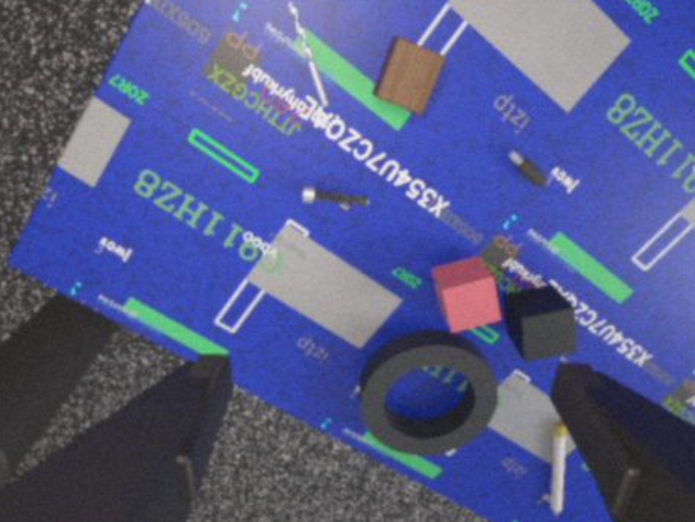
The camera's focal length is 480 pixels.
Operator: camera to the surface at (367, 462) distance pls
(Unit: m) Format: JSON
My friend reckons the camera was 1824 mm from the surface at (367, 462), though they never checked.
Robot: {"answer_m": 1.334}
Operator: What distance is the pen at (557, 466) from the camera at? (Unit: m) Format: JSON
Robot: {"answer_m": 0.451}
